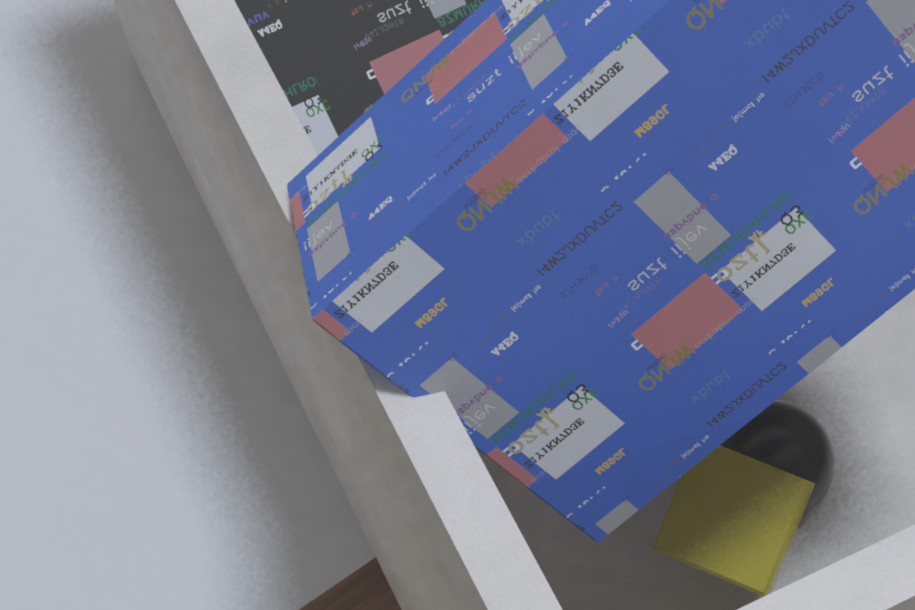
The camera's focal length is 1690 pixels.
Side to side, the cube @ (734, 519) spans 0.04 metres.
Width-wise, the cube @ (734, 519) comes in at 0.04 metres.
